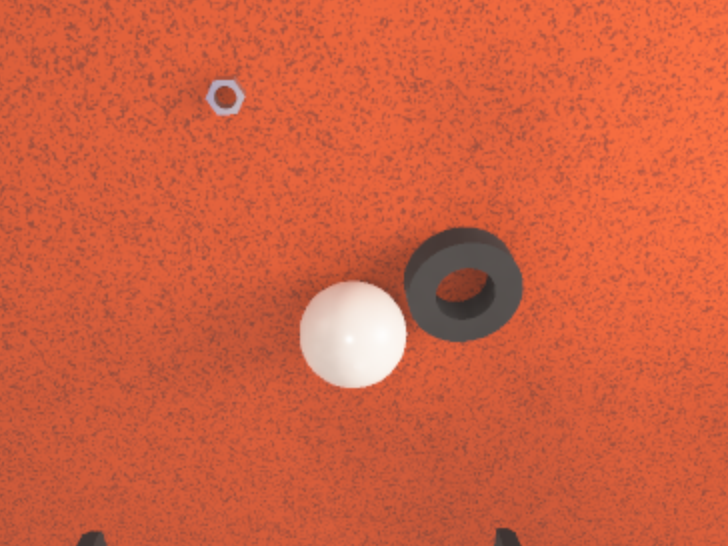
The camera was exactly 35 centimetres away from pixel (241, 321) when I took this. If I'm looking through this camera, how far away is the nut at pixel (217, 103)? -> approx. 29.2 centimetres
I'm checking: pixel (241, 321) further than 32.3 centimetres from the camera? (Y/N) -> Y
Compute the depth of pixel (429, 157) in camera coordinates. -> approx. 31.6 centimetres
